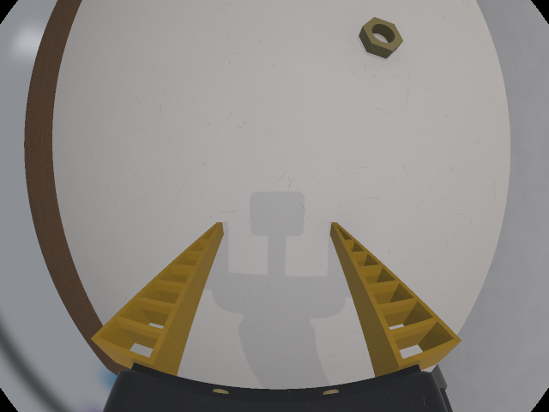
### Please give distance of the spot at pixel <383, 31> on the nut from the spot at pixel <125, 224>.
approx. 35.2 centimetres

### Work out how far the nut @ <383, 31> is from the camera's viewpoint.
approx. 11.5 centimetres

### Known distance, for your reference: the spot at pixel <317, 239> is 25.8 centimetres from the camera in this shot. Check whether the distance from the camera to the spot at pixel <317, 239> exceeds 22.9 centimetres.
yep

